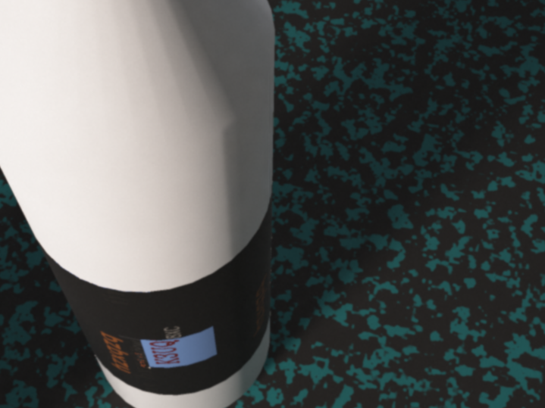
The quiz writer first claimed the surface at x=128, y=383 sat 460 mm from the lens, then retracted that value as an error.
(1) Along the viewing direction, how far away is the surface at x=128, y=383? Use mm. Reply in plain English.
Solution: The surface at x=128, y=383 is at a depth of 386 mm.
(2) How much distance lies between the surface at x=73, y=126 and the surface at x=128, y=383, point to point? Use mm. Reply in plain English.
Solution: Measured point to point, the surface at x=73, y=126 and the surface at x=128, y=383 are 200 mm apart.
